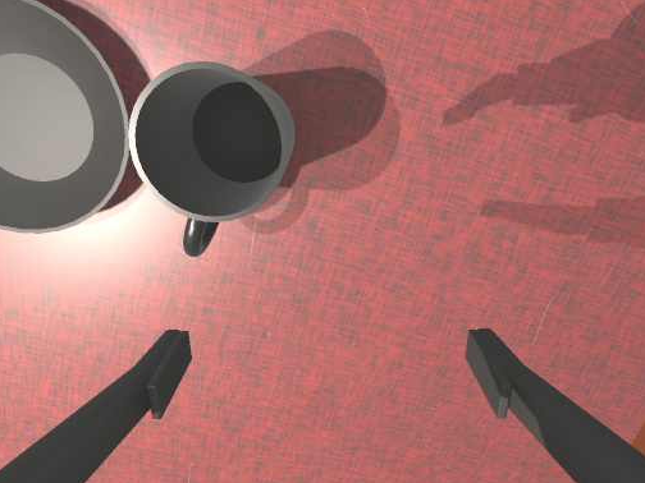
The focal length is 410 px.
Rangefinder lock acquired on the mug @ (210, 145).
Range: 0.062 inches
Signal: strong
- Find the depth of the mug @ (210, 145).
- Roughly 11.4 inches. The 0.062 inches figure must have the wrong number or unit.
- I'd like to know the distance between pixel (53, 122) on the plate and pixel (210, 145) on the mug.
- Looks like 4.3 inches.
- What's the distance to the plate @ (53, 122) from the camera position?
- Close to 11.1 inches.
